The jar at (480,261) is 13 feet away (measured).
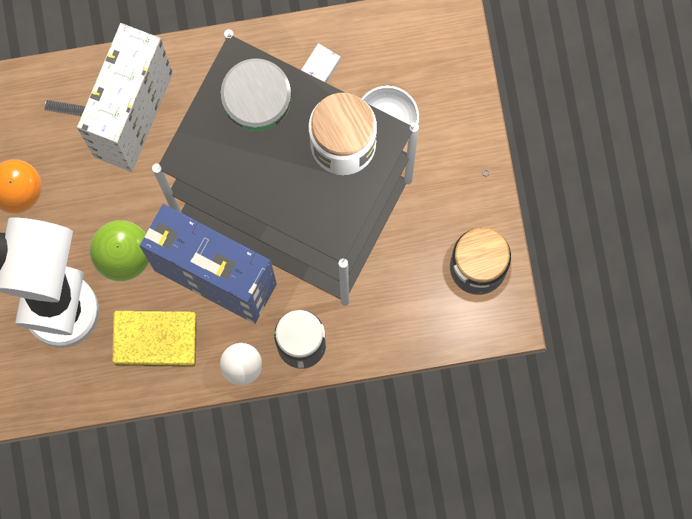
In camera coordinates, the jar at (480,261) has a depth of 13 feet.
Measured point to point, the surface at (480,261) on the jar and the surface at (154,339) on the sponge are 1.9 feet apart.
